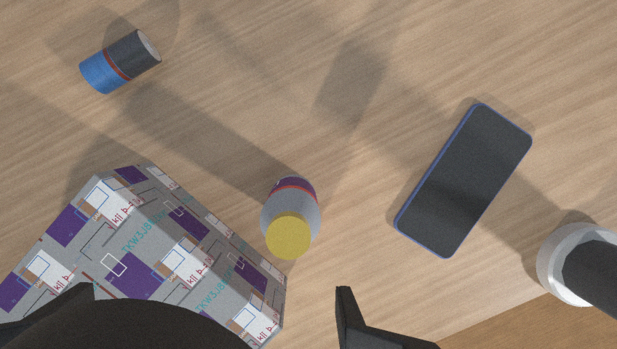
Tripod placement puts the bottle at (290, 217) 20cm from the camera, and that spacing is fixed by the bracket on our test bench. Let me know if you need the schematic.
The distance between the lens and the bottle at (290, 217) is 20cm.
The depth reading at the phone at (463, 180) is 32cm.
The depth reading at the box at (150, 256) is 24cm.
